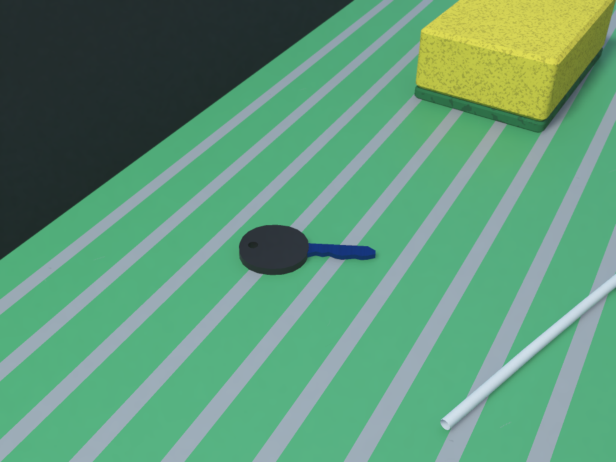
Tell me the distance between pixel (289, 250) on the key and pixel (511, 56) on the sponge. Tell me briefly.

Around 15.1 cm, point to point.

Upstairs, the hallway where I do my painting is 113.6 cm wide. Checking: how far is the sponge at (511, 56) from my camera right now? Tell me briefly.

Roughly 35.4 cm from the viewpoint.

